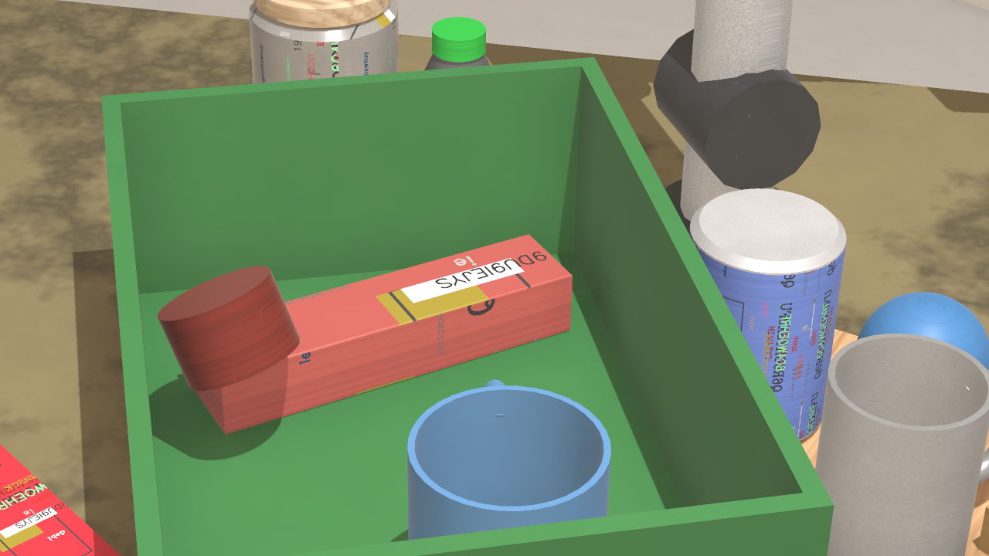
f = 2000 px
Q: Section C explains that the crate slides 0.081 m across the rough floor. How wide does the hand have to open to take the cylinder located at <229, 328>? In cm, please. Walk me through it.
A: Depth: about 92.8 cm
Endpoints: (174, 353), (284, 304)
Size in pixels = sqrt((284 - 174)^2 + (353 - 304)^2) = 120 px
Actual size = depth * size in pixels / focal length = 92.8 * 120 / 2000 = 5.6 cm
